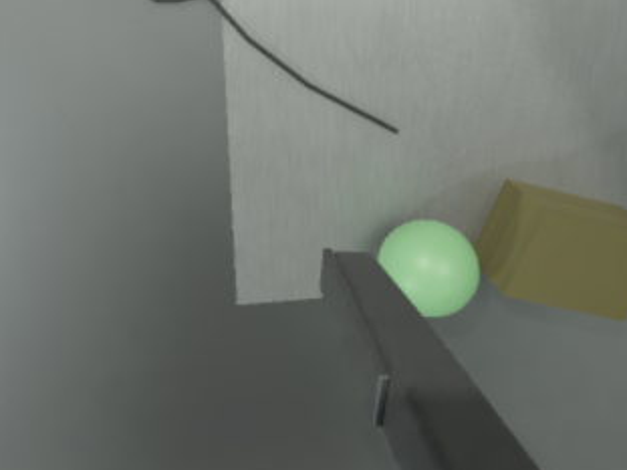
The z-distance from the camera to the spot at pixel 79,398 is 446 millimetres.
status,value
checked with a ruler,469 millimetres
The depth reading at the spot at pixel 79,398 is 469 millimetres.
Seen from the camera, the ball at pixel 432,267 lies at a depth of 406 millimetres.
